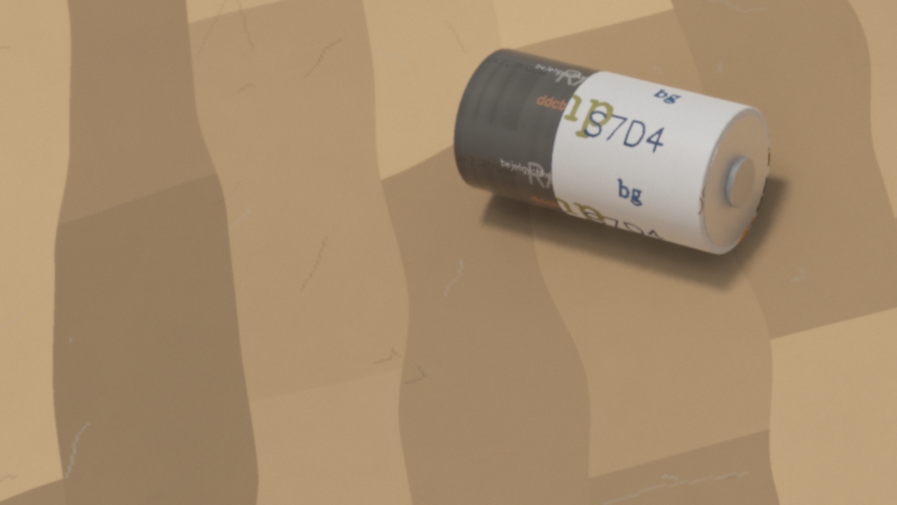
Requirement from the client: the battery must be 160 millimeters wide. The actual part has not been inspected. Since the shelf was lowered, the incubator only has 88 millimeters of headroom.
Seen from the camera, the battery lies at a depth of 466 millimeters.
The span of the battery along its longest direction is 55 millimeters.
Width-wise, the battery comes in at 25 millimeters.
